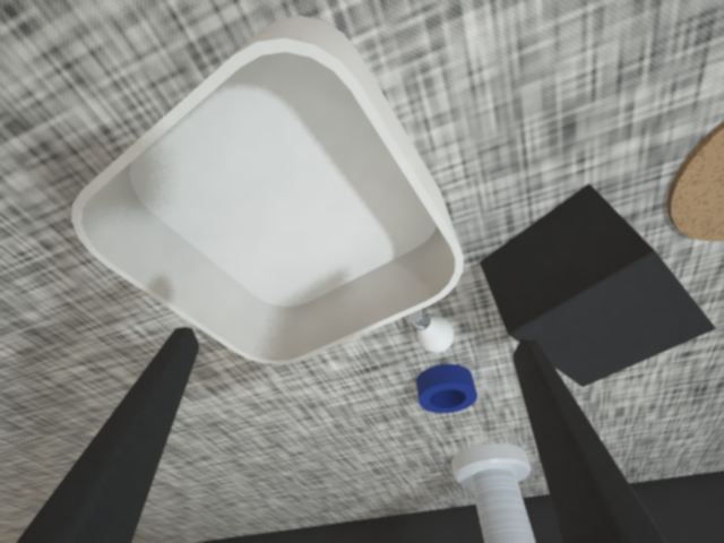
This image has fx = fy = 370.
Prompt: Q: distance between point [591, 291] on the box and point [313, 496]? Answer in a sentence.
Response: They're about 0.511 m apart.

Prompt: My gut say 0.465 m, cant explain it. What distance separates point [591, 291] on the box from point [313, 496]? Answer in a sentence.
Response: The distance is about 0.511 m.

